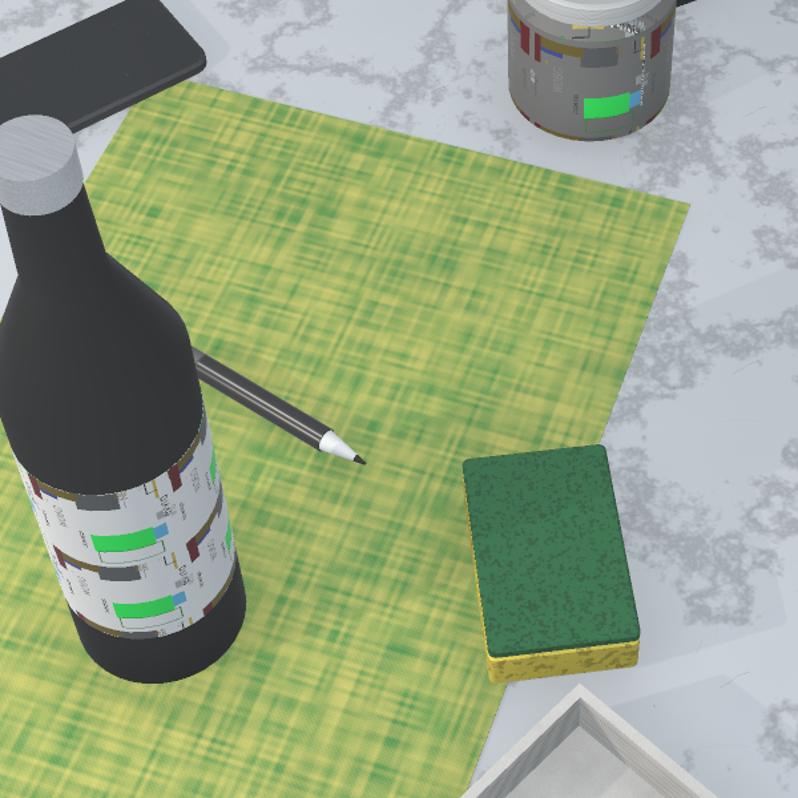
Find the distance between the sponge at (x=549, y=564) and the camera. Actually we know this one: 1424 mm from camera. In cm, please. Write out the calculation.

Depth ≈ 142.4 cm, as given
No estimate is needed, so the answer is 142.4 cm.
